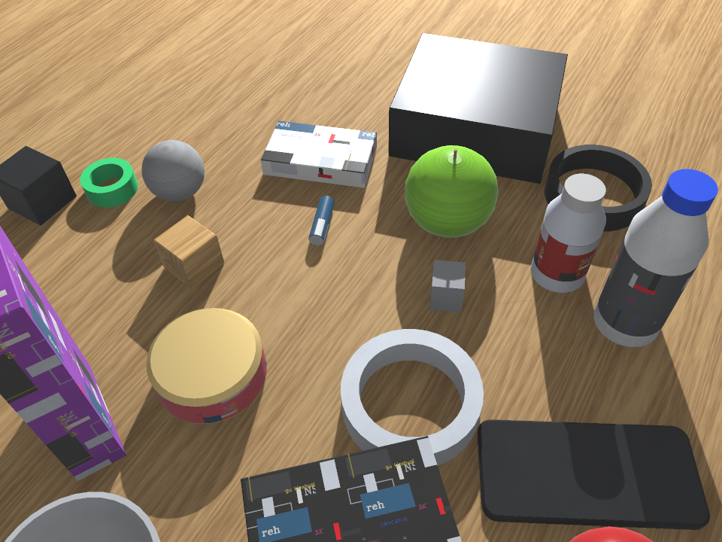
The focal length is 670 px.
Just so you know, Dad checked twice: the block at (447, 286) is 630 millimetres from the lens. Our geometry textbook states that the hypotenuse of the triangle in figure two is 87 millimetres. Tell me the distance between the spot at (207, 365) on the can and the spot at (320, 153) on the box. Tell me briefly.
Straight line: 304 millimetres.

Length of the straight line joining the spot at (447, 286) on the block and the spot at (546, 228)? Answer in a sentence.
I get 107 millimetres.

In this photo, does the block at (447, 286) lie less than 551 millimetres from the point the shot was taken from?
no

